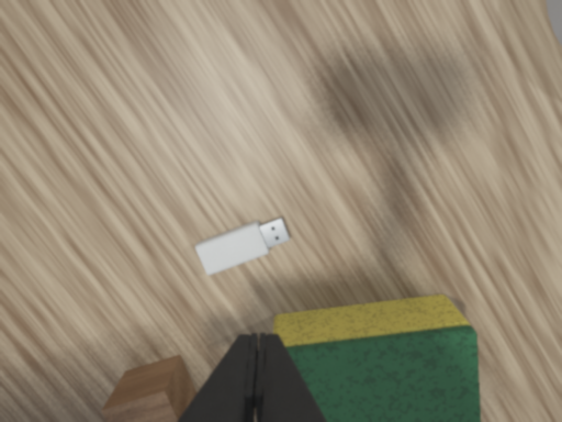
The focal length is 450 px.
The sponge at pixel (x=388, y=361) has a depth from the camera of 20 cm.
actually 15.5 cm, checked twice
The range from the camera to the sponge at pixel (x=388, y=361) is 15.5 cm.
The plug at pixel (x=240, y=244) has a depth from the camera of 17.1 cm.
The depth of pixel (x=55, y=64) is 16.4 cm.
